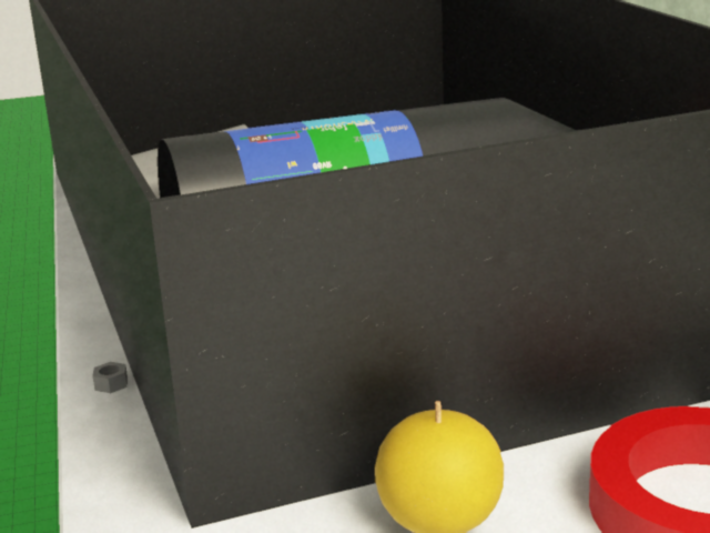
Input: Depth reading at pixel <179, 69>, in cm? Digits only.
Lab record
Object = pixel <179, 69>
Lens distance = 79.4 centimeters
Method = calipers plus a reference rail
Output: 79.4
